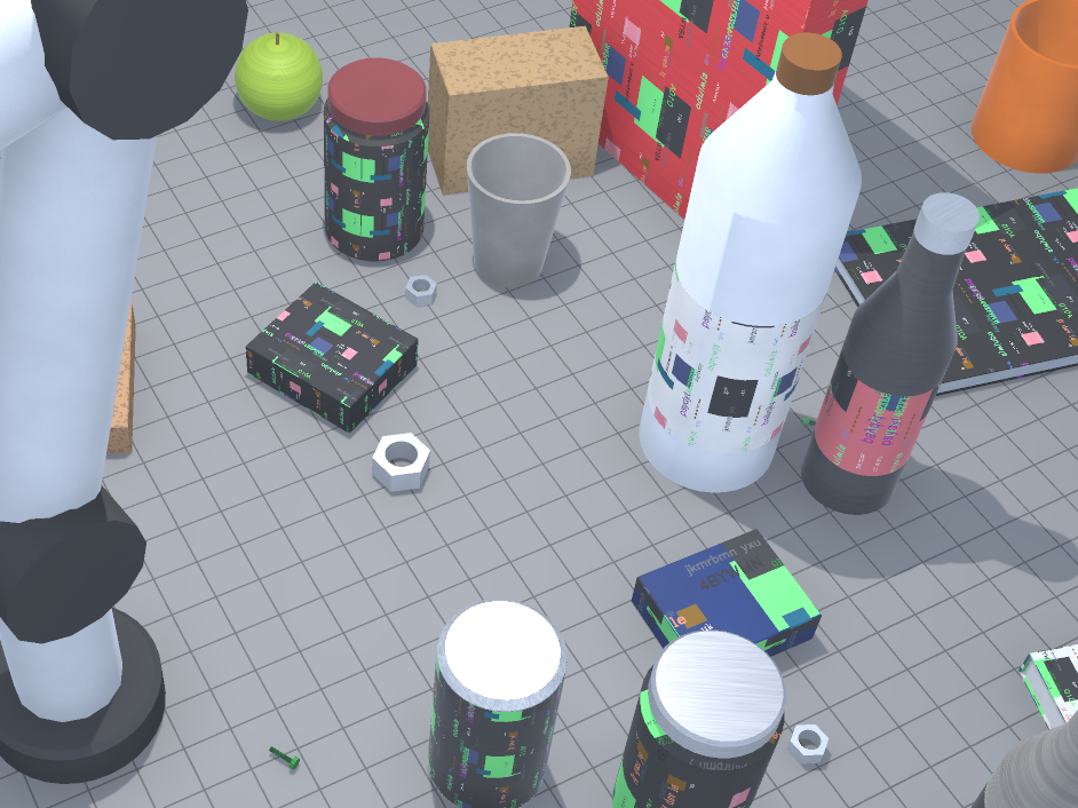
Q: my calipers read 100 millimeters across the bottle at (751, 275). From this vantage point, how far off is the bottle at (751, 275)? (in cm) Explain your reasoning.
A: Real size ≈ 10.0 cm (from the question)
Opposite edges: (681, 237), (828, 285)
Size in pixels = √((828 − 681)² + (285 − 237)²) = 155 px
Focal length ≈ 1670 px
Distance = focal length × real size / size in pixels = 1670 × 10.0 / 155 = 107.7 cm
